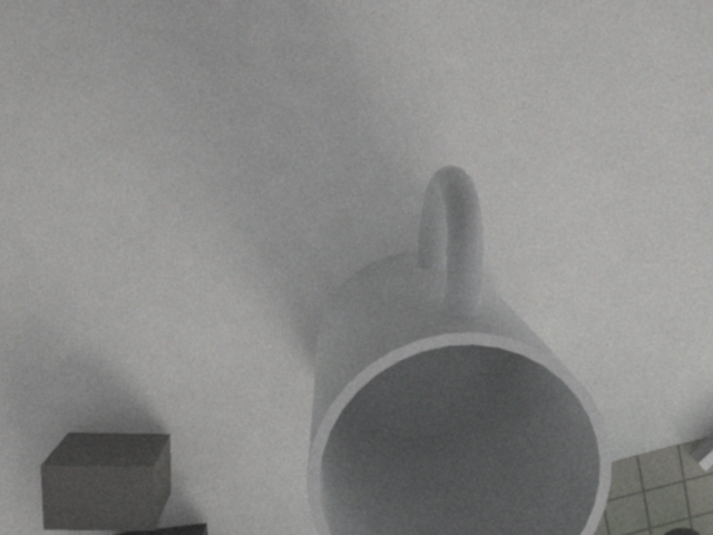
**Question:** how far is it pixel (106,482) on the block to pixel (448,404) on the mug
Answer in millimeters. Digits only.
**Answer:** 129

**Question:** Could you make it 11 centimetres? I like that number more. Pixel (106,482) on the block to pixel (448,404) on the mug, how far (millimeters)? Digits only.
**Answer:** 129

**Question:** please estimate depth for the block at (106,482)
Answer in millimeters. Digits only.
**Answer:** 263

